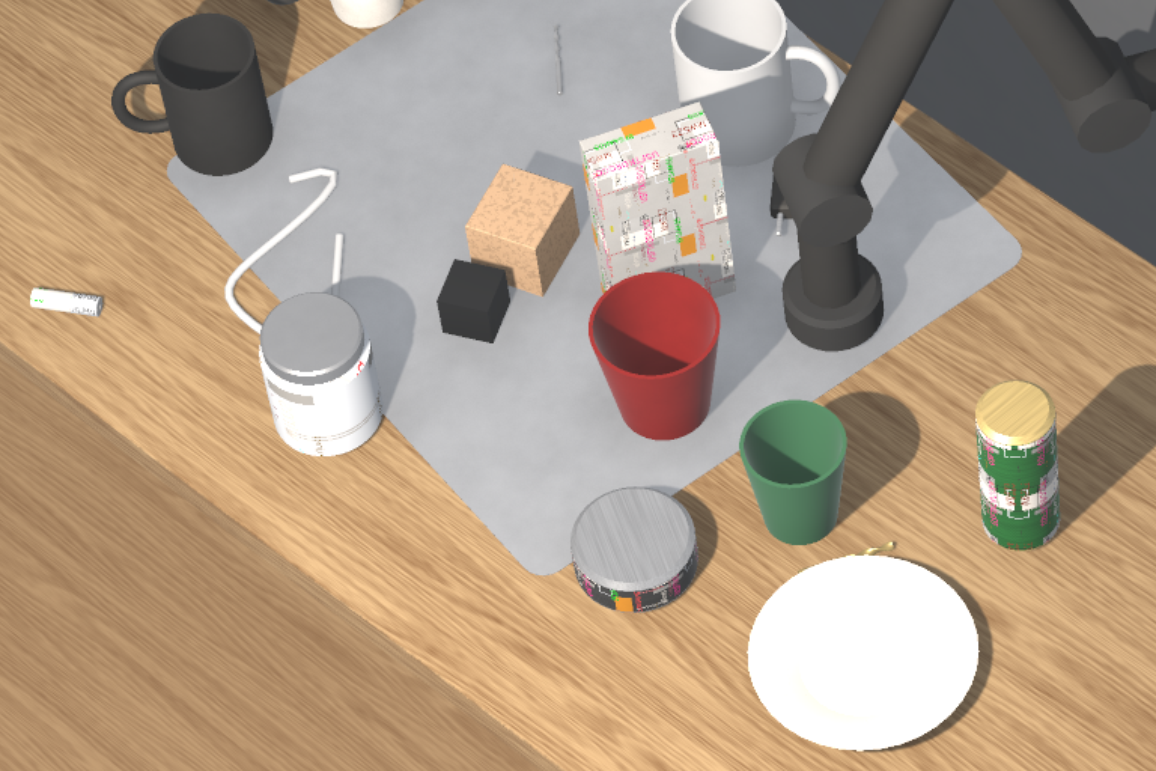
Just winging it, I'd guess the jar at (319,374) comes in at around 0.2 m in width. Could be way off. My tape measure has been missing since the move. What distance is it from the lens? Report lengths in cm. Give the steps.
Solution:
Actual size ~ 7.6 cm
Opposite edges: (265, 386), (374, 362)
Size in pixels = sqrt((374 - 265)**2 + (386 - 362)**2) = 112 px
Focal length ~ 5660 px
Distance from the camera = focal length * actual size / size in pixels = 5660 * 7.6 / 112 = 384.1 cm
